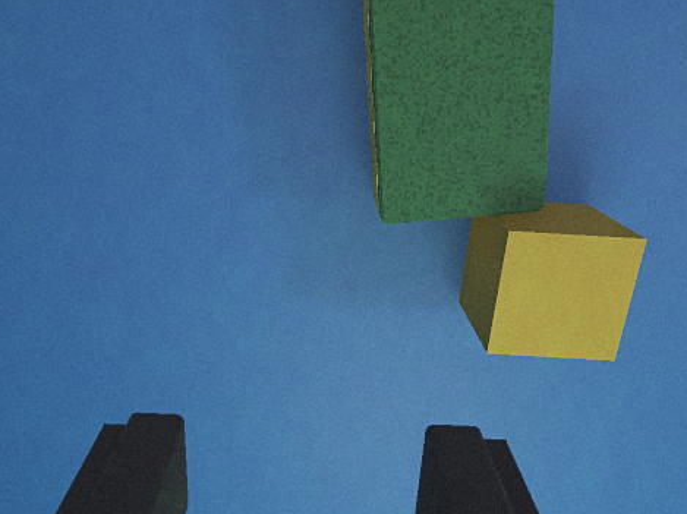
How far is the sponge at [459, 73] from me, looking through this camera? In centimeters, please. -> 21.8
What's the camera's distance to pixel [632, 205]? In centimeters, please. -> 27.2
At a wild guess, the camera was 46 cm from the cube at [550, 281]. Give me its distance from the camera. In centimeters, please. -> 22.8
